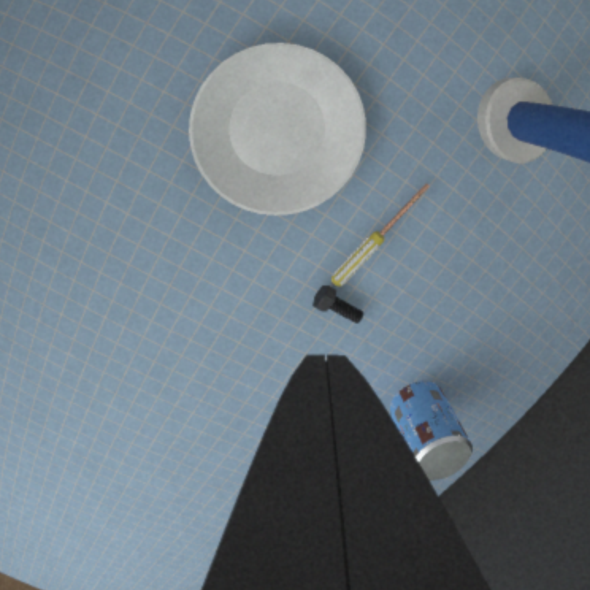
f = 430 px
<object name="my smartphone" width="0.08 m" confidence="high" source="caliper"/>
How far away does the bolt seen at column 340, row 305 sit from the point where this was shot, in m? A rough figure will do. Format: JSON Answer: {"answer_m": 0.45}
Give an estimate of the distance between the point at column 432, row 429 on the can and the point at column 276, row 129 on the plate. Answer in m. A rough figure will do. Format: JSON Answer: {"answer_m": 0.35}
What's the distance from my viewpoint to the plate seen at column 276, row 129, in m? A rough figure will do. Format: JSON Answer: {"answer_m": 0.38}
